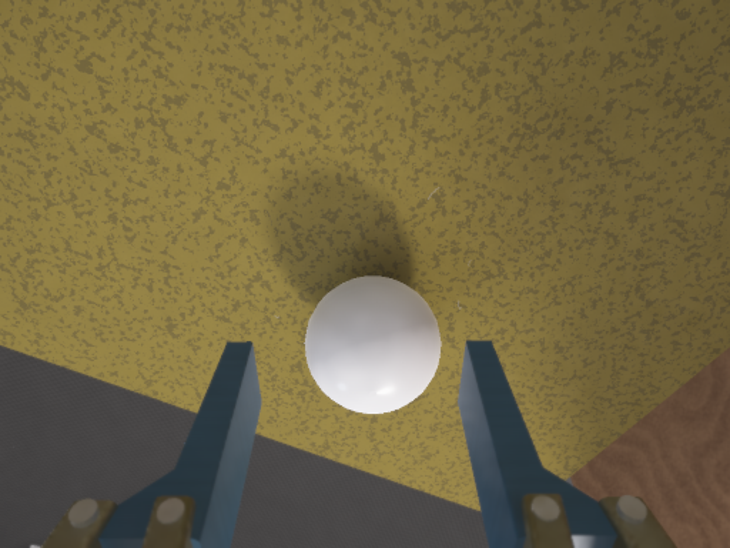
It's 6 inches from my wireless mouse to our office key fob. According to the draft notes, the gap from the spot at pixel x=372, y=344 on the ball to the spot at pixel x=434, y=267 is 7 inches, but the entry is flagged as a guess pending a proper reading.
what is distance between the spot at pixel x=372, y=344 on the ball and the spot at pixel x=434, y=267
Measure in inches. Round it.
2 inches
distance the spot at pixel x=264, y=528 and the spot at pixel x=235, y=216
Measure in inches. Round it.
60 inches
